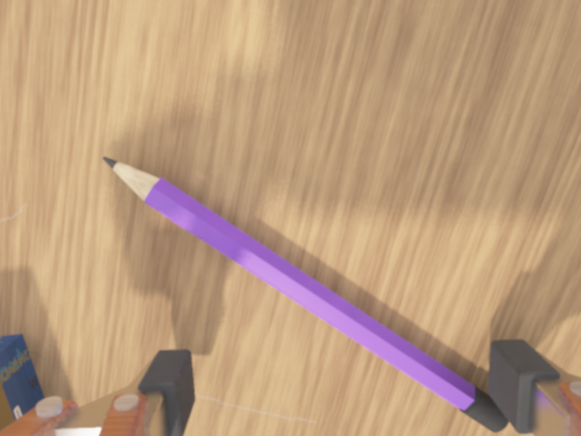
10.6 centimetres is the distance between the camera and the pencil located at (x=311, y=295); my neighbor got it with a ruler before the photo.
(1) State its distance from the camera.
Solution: 10.6 centimetres
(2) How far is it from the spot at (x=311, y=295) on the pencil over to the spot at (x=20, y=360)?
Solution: roughly 7.9 centimetres
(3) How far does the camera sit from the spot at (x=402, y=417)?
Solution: roughly 12.2 centimetres
